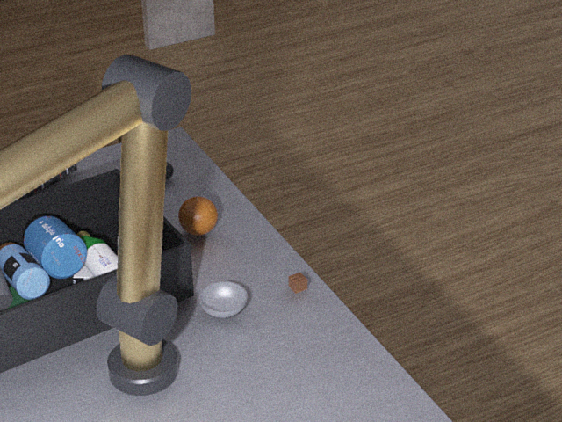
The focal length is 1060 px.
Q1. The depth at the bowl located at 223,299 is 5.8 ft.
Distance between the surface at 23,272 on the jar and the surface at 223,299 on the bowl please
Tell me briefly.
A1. It comes to 1.1 ft.

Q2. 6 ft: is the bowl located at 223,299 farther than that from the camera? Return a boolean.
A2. false

